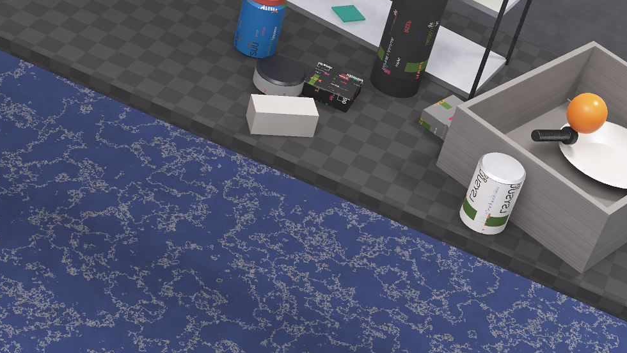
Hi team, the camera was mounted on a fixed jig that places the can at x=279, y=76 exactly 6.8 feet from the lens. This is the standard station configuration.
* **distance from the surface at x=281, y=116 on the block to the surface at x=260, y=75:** 0.4 feet
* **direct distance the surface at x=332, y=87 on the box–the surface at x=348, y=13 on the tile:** 0.9 feet
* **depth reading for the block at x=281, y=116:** 6.5 feet
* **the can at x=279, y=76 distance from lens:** 6.8 feet
